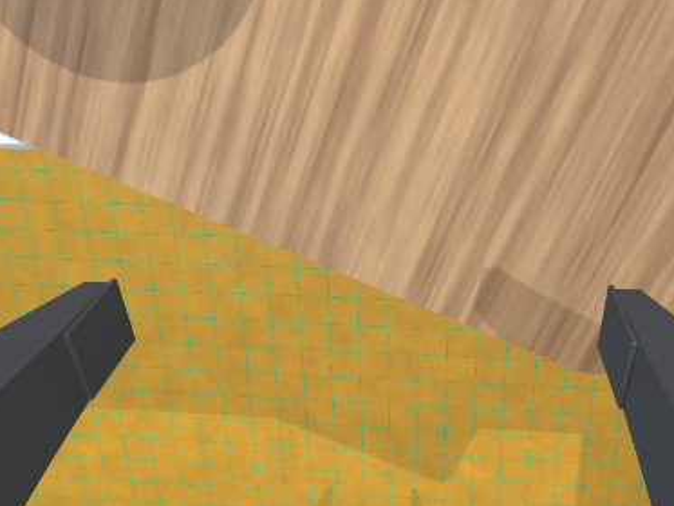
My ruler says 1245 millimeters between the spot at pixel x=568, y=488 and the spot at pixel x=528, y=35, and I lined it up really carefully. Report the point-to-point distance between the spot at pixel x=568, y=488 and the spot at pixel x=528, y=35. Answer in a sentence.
I'll go with the given 1245 millimeters.
